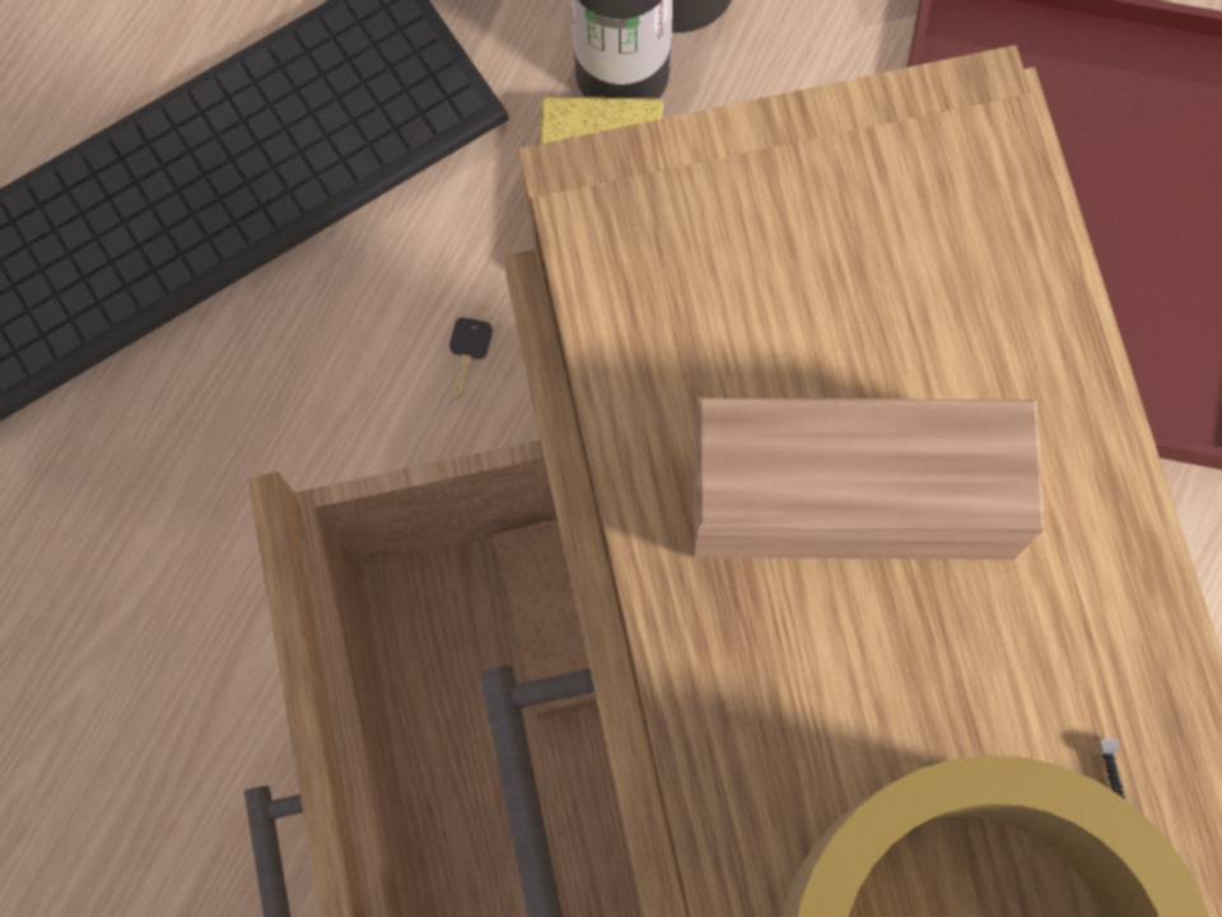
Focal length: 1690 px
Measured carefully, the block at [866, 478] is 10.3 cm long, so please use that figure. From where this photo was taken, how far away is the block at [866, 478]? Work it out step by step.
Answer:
Actual size = 10.3 cm (as stated)
Endpoints: (694, 478), (1040, 478)
Size in pixels = 1040 − 694 = 346 px
Depth = focal length × actual size ÷ size in pixels = 1690 × 10.3 ÷ 346 = 50.3 cm
